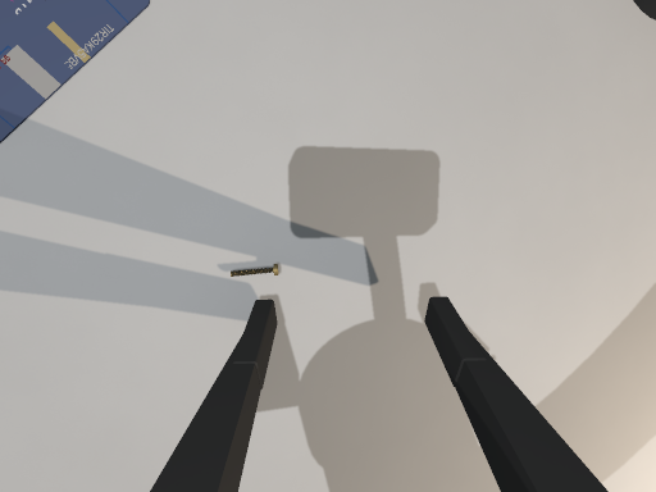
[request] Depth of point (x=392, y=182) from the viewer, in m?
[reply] 0.135 meters
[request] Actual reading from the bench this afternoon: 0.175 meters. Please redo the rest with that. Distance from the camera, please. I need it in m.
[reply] 0.175 meters
